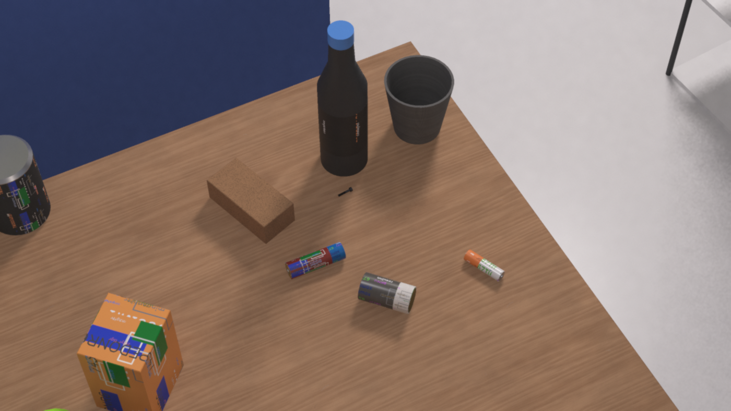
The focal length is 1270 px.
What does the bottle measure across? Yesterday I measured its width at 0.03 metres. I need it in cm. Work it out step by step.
Actual size = 3.0 cm (as stated)
No estimate is needed, so the answer is 3.0 cm.
